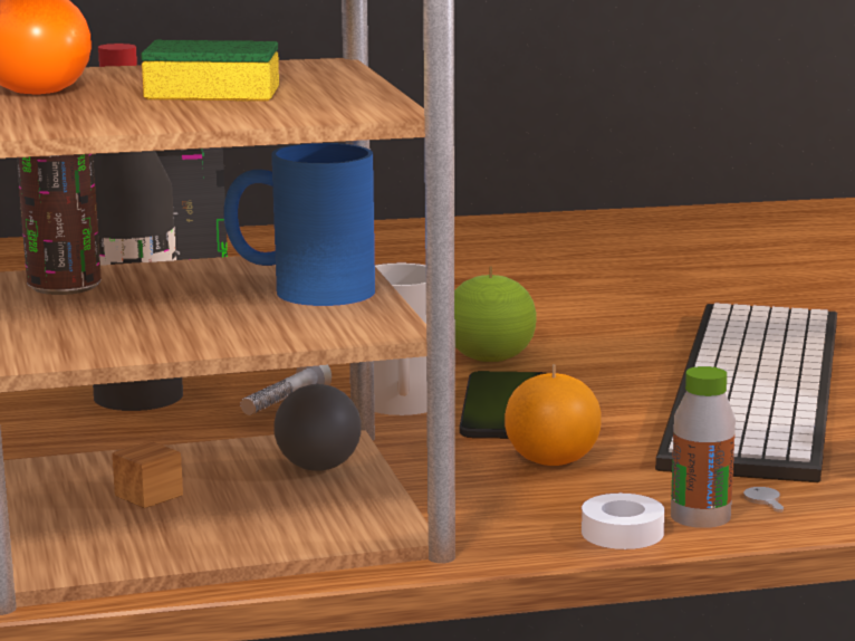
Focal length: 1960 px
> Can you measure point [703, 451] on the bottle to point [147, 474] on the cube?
1.3ft
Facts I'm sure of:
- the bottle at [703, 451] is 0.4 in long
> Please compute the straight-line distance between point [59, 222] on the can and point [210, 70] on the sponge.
0.6ft
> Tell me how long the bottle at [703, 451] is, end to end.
About 0.4ft, going by the photo. Is 0.4 in a typo?
